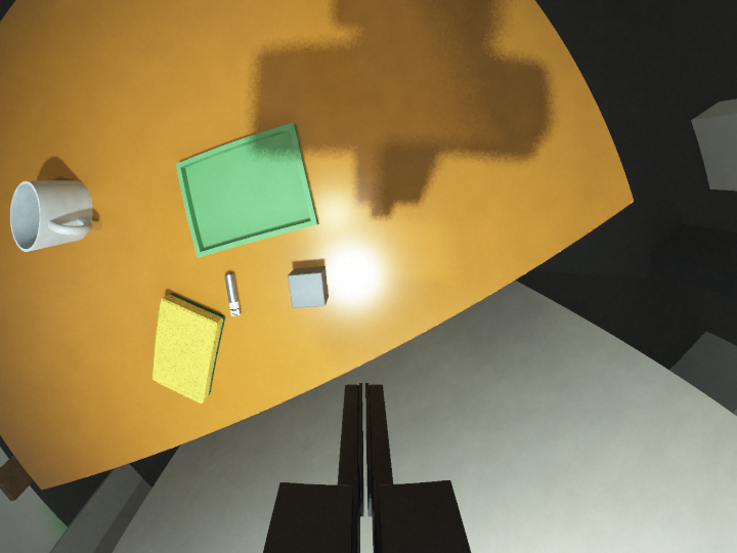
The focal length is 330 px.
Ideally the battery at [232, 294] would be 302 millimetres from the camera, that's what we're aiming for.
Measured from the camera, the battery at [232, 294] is 311 millimetres away.
